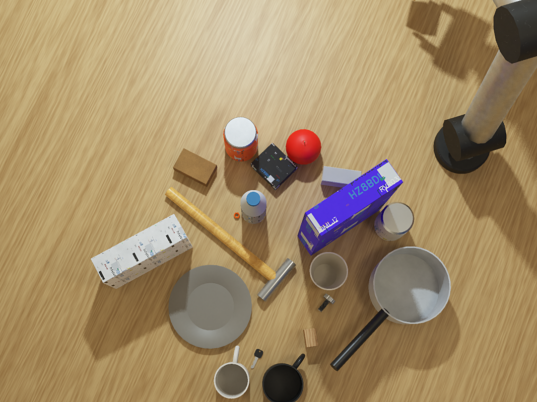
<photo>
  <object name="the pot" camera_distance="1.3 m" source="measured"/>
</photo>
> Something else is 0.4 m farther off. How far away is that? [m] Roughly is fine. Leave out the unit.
1.7
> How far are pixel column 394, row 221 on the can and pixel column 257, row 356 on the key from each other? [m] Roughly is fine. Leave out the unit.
0.3
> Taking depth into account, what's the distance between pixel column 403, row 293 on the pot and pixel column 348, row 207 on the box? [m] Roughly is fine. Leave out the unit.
0.3
